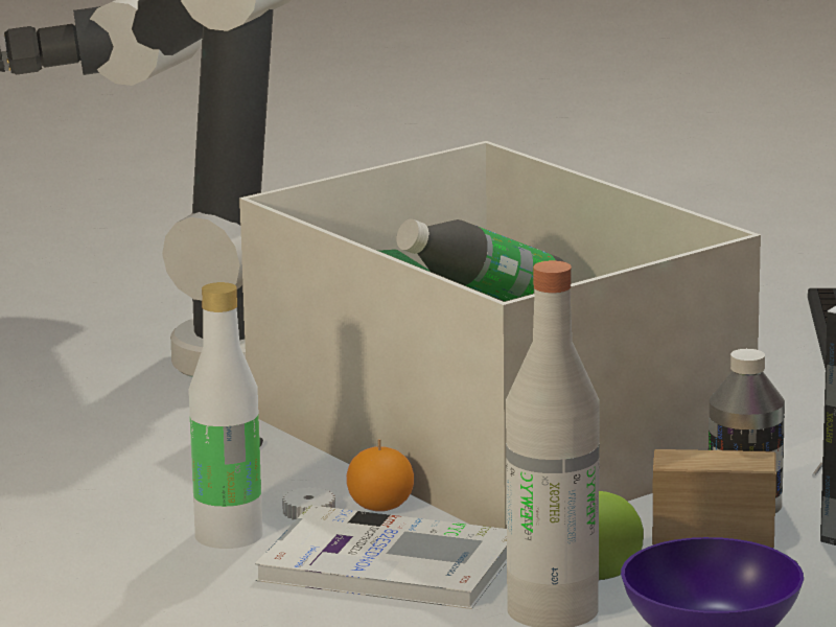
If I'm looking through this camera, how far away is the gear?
2.73 metres

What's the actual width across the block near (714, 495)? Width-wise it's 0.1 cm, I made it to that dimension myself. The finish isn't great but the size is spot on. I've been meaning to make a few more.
That 0.1 cm doesn't fit this picture. I'd estimate 0.1 metres.

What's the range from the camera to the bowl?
2.52 metres

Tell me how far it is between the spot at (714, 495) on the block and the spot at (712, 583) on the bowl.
0.12 metres

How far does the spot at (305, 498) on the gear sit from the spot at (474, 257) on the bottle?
0.29 metres

